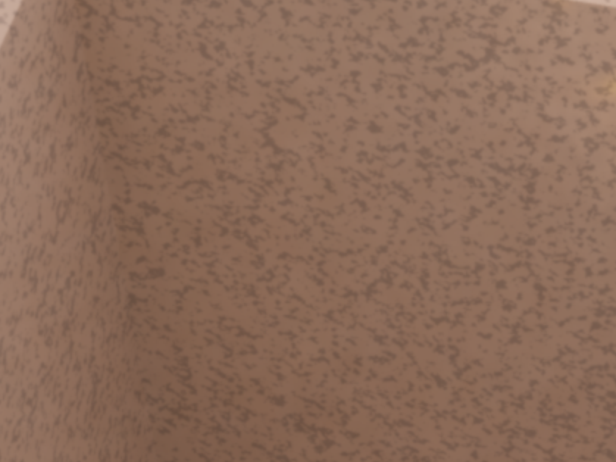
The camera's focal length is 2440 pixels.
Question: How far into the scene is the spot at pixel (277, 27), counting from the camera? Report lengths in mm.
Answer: approx. 244 mm

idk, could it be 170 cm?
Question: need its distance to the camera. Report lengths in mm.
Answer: approx. 244 mm

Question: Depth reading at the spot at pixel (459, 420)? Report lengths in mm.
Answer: approx. 290 mm

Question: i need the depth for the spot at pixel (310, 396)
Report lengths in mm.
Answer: approx. 295 mm

